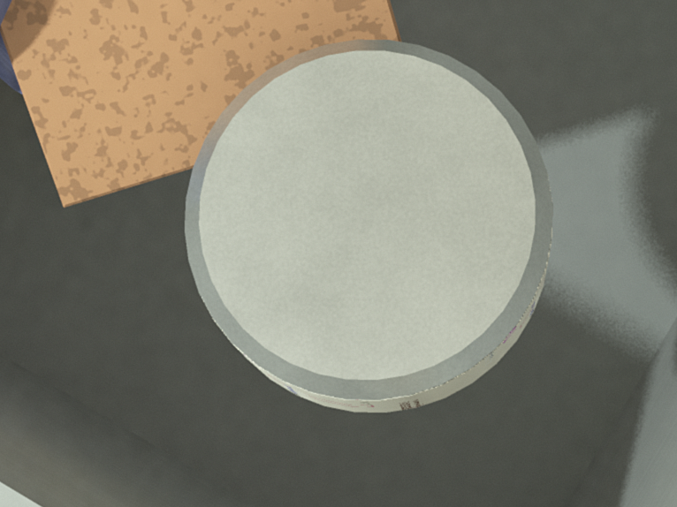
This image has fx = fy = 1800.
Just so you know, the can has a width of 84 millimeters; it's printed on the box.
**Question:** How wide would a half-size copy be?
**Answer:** 42 millimeters

